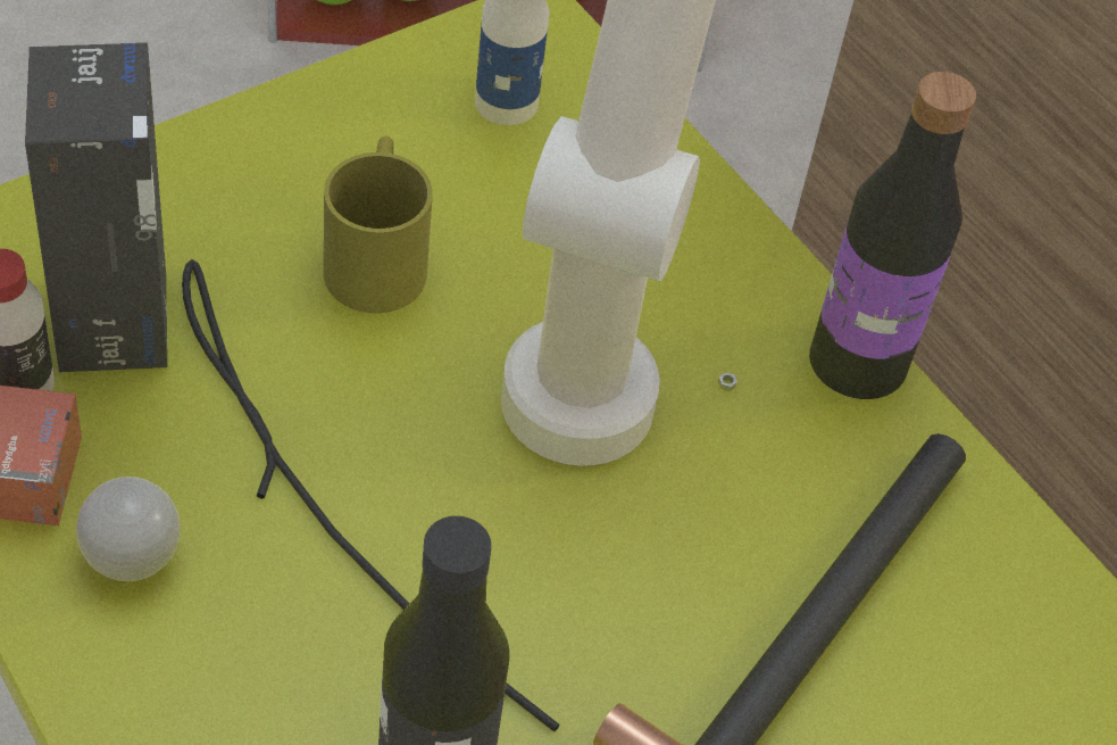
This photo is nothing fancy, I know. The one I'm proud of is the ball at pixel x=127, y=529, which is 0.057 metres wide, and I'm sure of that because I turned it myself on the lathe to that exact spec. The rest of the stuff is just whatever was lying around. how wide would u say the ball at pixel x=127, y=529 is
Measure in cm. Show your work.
True size ~ 5.7 cm (from the question)
So the width is 5.7 cm.
